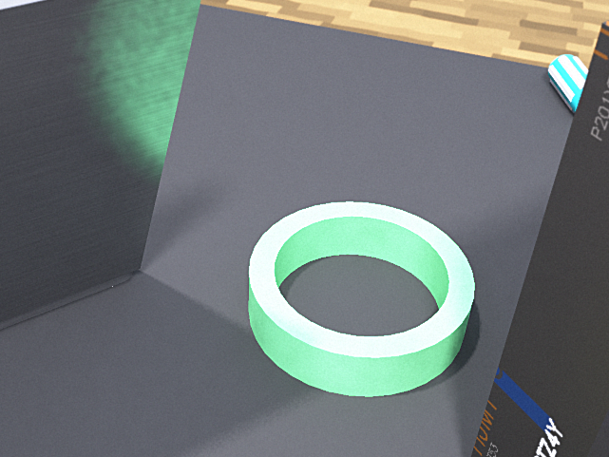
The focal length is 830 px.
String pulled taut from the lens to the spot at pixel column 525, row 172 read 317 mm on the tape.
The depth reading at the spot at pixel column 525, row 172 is 317 mm.
